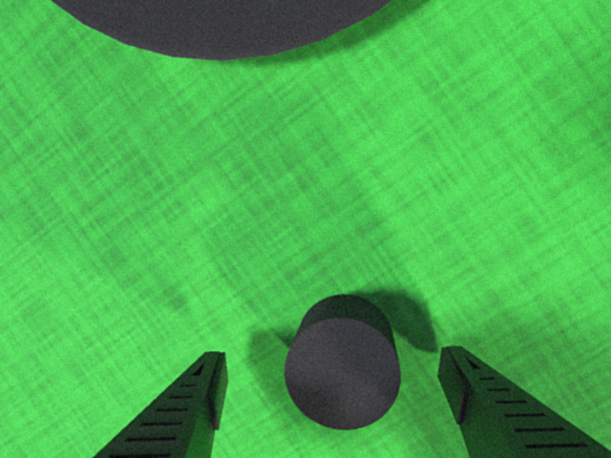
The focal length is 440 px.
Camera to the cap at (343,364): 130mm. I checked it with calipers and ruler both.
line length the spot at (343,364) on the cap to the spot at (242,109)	92mm
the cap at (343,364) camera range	130mm
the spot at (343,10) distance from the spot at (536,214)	90mm
